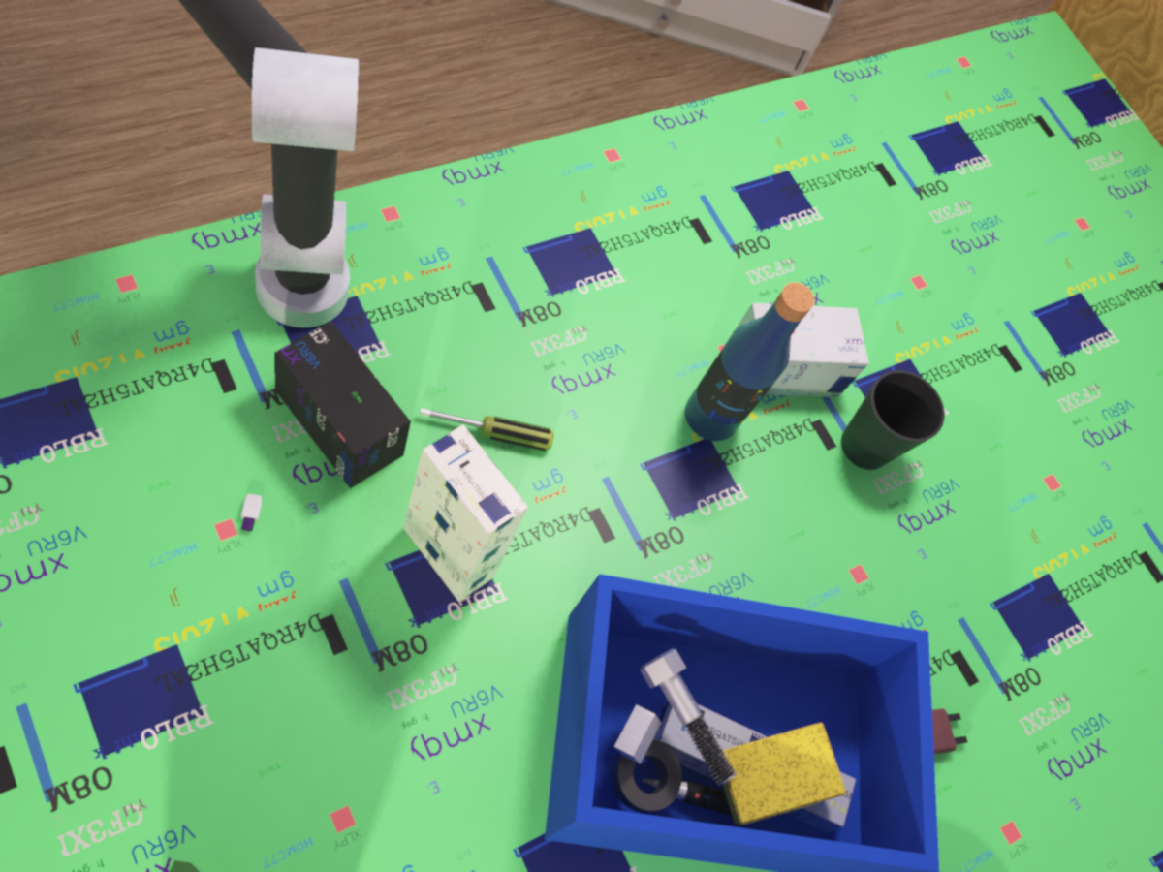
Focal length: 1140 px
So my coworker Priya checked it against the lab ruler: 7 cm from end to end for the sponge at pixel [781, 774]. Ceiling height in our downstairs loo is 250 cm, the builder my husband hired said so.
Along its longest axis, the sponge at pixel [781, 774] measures 7 cm.
